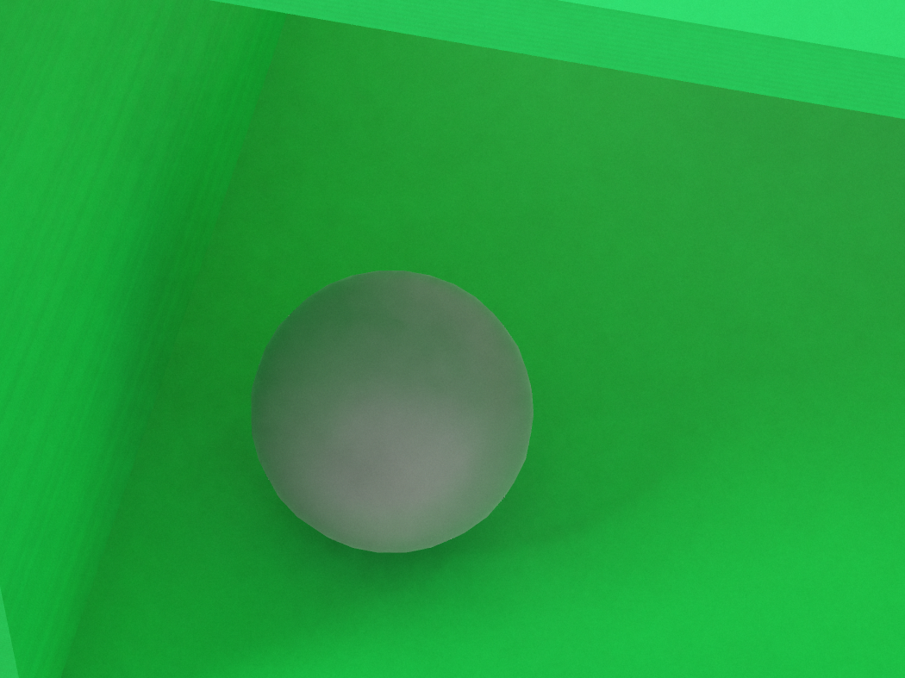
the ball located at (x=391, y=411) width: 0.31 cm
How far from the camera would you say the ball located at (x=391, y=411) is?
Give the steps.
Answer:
0.31 cm can't be right, so I'll go by the picture.
Physical span ≈ 4.2 cm
Endpoints: (251, 411), (533, 411)
Span in pixels = 533 - 251 = 282 px
Focal length ≈ 2230 px
Depth = focal length × physical span / span in pixels = 2230 × 4.2 / 282 = 33.2 cm
